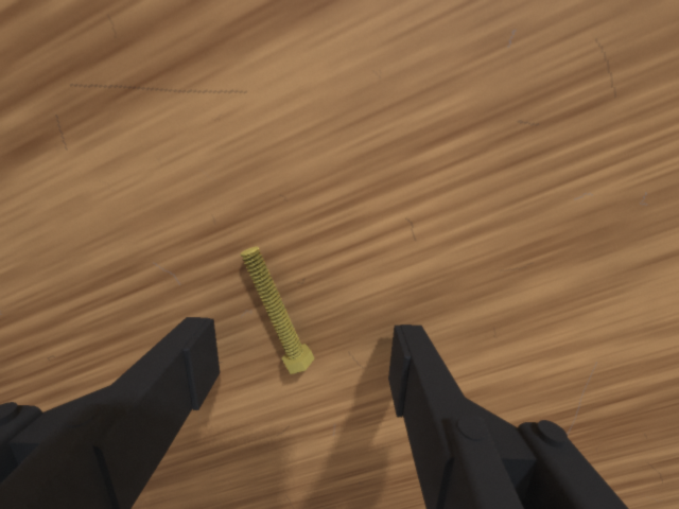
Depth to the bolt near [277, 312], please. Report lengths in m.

approx. 0.09 m

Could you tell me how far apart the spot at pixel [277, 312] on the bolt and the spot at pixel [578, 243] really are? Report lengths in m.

approx. 0.096 m

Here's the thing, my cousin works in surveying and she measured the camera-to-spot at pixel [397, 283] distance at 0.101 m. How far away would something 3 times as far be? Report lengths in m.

0.303 m

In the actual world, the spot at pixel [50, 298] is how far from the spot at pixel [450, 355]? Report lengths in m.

approx. 0.151 m

